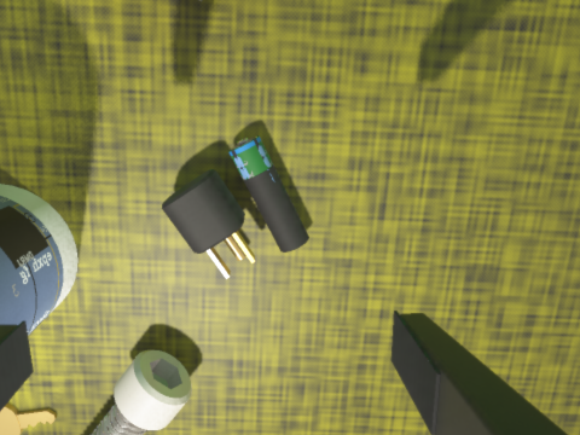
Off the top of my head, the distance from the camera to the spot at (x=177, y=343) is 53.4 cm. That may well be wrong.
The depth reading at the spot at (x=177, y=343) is 20.8 cm.
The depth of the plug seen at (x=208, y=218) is 16.5 cm.
